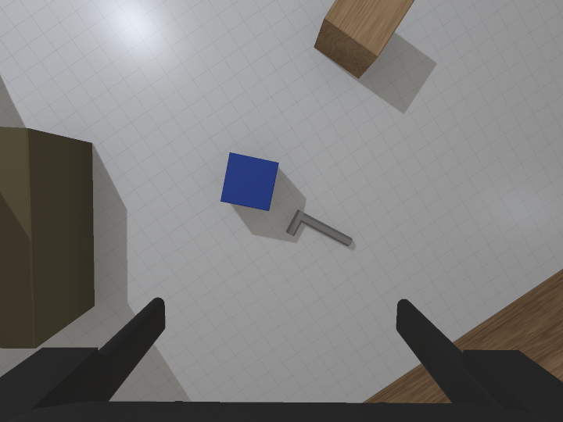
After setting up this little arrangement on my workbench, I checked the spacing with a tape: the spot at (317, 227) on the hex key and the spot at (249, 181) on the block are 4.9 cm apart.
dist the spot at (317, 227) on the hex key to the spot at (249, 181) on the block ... 4.9 cm
